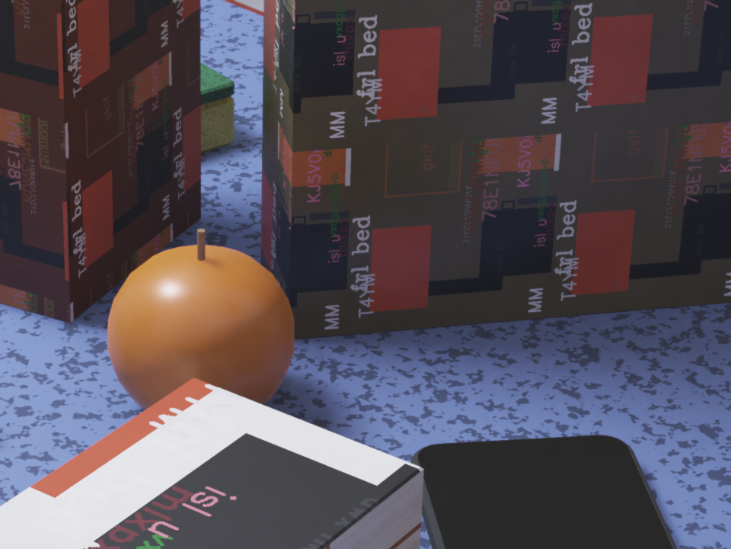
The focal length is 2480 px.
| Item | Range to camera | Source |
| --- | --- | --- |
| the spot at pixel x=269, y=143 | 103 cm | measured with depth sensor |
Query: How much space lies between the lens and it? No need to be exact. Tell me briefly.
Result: Depth: 103 cm.
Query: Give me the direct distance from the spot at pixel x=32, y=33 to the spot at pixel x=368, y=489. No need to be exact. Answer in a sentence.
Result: I get 25 cm.
